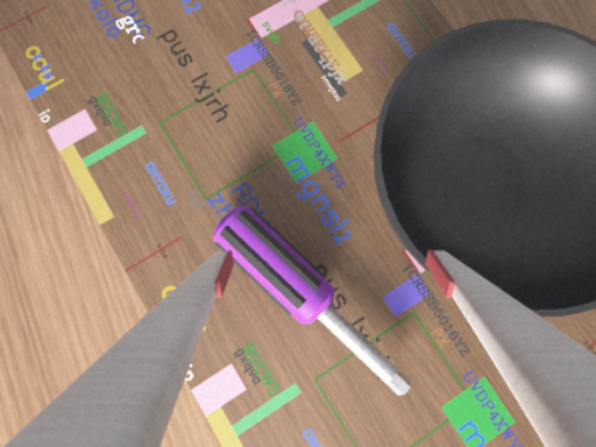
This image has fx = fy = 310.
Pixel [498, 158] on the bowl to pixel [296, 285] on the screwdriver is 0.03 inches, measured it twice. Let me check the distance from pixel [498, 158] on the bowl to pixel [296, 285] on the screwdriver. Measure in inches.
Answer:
I think there's been a mix-up: it looks like 5.7 inches, not 0.03 inches.
